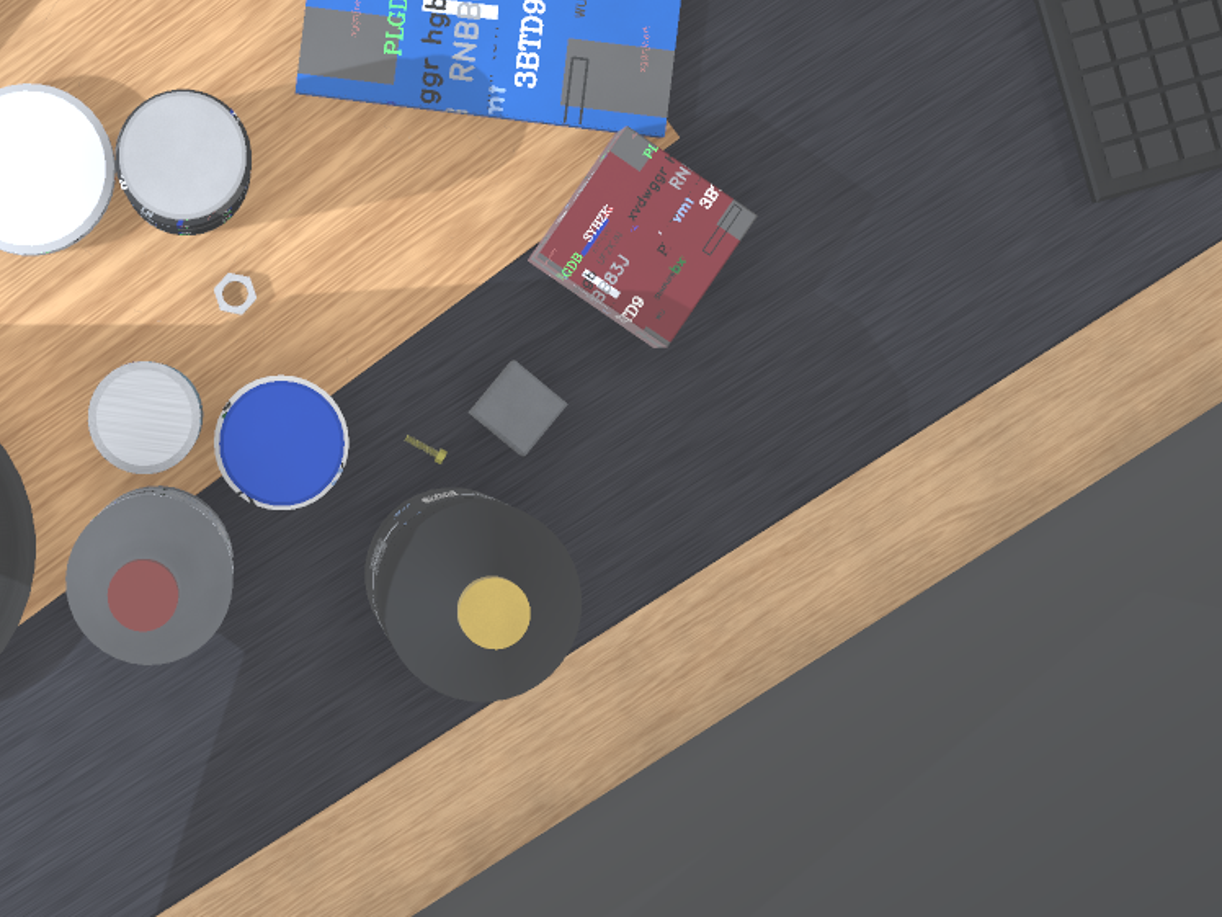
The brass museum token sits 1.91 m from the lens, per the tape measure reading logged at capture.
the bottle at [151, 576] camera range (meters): 1.56
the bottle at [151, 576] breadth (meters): 0.08
